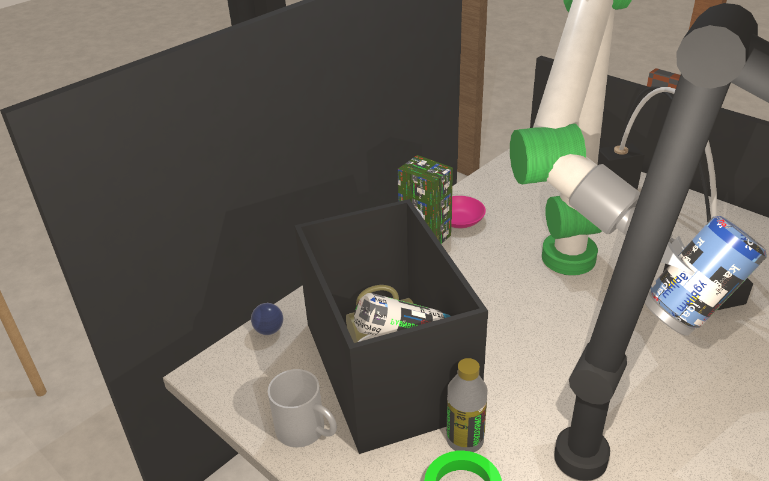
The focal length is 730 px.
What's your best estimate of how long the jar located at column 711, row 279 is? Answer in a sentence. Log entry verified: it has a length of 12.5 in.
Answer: It's 12.5 in long.
